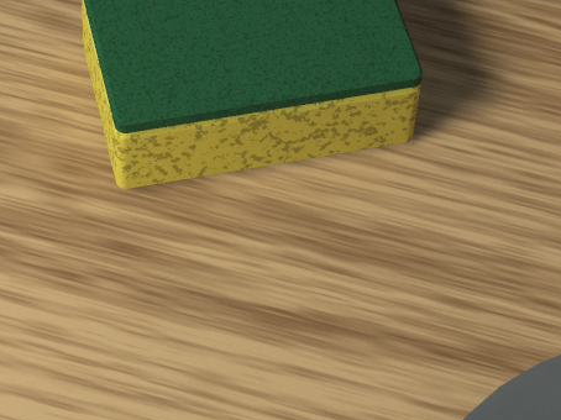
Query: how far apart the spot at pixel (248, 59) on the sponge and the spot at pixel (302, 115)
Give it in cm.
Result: Approximately 2.4 centimetres.
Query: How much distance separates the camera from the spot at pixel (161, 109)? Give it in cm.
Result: Approximately 63.9 centimetres.
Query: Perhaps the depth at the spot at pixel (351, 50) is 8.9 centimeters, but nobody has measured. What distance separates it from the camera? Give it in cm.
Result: Approximately 65.7 centimetres.
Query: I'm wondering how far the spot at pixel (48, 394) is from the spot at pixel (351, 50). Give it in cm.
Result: Approximately 14.6 centimetres.
